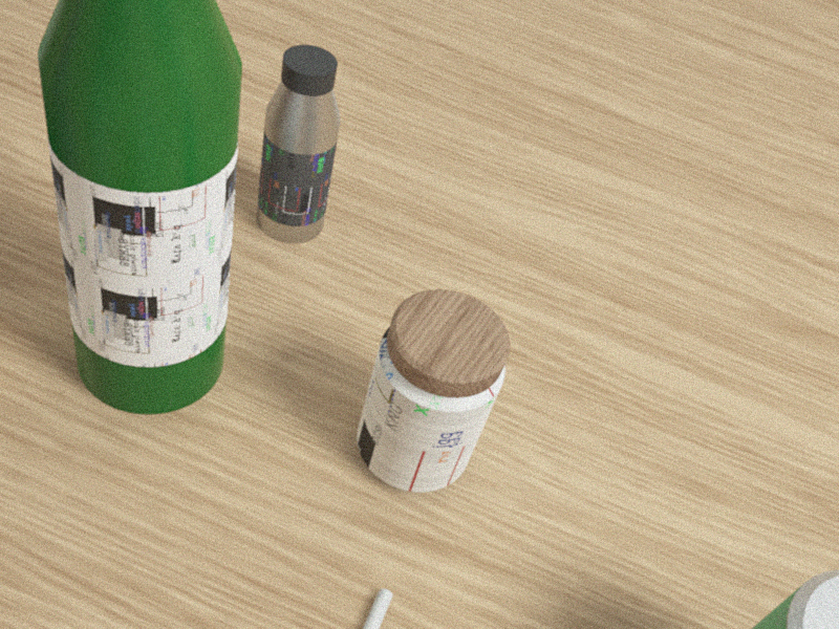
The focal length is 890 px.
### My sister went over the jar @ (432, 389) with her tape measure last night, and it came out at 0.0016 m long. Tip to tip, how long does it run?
I think there's been a mix-up: it looks like 0.105 m, not 0.0016 m.

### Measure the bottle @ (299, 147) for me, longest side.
I'd say 0.123 m.

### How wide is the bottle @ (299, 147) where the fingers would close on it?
I'd say 0.041 m.

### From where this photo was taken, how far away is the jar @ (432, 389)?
0.395 m from the camera.

